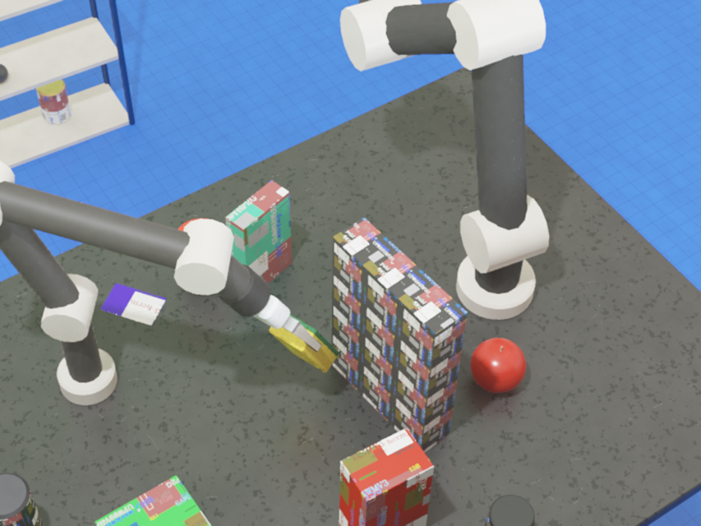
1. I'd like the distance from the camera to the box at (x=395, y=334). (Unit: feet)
roughly 5.5 ft
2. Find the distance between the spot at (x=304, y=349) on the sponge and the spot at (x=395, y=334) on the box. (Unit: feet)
roughly 0.4 ft
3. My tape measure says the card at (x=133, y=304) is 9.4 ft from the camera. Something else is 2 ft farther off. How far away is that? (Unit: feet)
11.4 ft
